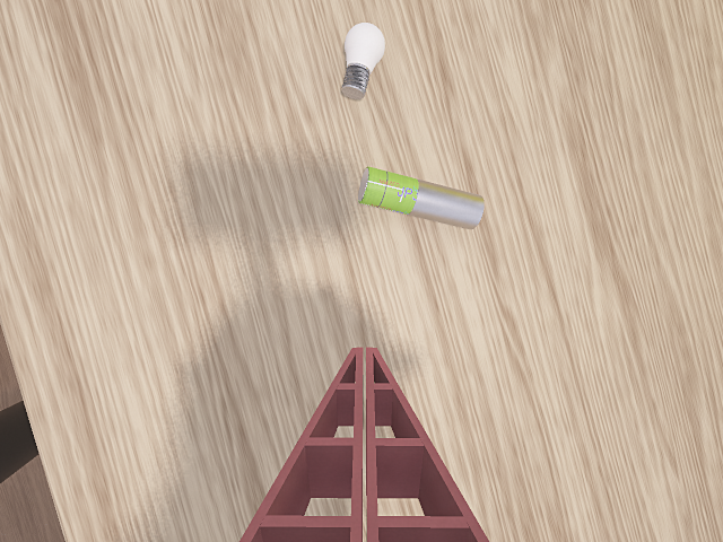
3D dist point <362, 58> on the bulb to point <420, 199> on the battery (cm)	8
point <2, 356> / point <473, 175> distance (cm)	112
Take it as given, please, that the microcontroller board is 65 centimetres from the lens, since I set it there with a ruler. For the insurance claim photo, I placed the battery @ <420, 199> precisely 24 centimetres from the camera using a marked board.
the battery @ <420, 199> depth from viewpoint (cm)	24
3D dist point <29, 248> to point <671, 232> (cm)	39
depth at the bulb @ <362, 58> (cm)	24
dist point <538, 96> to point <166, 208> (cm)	24
